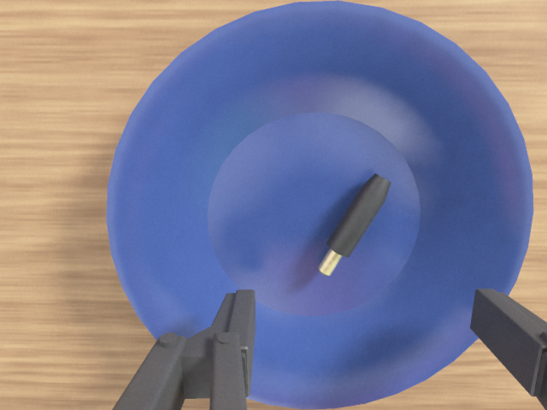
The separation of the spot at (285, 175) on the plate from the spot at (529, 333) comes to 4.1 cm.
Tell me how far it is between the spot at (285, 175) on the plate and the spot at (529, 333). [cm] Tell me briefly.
The answer is 4.1 cm.
